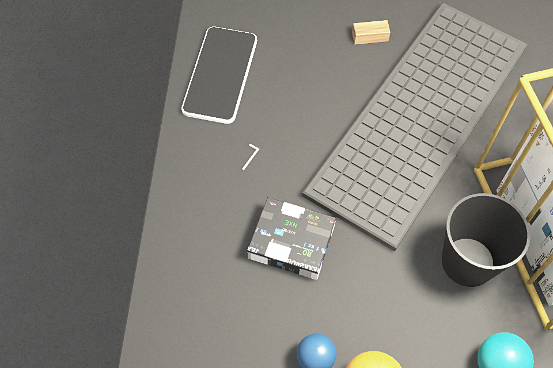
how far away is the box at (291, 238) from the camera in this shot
85.1 cm
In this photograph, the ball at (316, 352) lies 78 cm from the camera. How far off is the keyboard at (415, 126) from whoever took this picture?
94 cm
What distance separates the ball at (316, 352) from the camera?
78 cm
